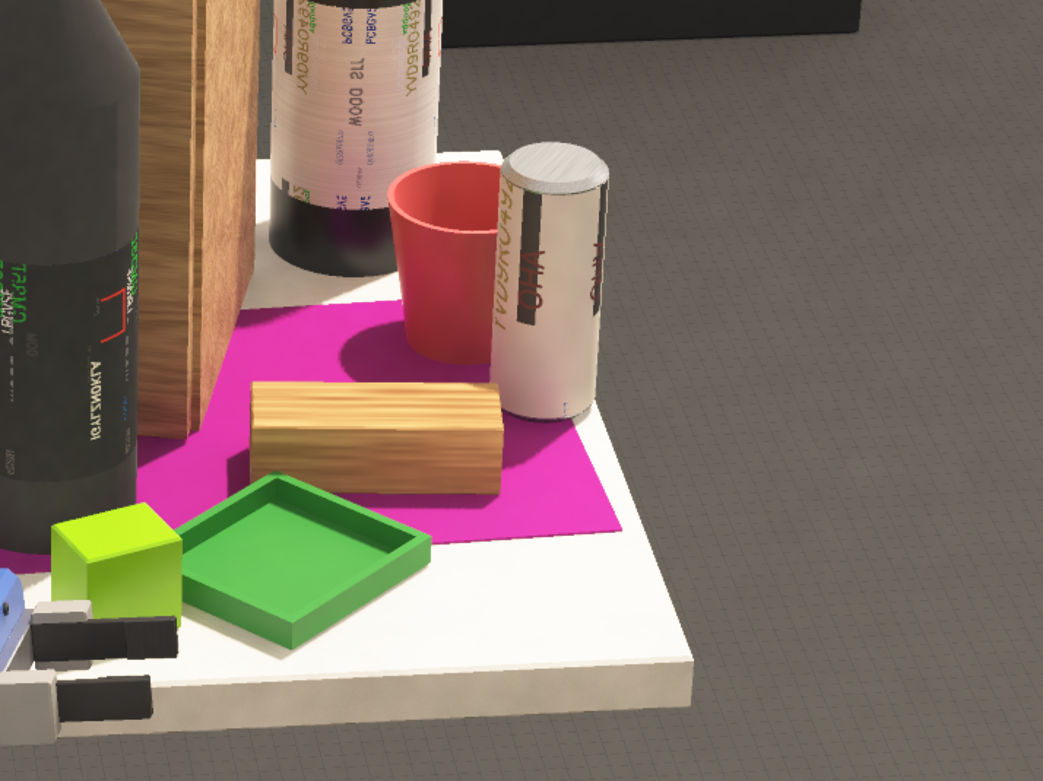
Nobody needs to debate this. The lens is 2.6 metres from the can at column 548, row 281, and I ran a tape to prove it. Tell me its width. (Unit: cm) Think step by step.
Depth ≈ 260.0 cm (from the question)
Edge pixels: (496, 279), (601, 285)
Size in pixels = √((601 - 496)² + (285 - 279)²) = 105 px
Focal length ≈ 4820 px
True size = depth × size in pixels / focal length = 260.0 × 105 / 4820 = 5.7 cm
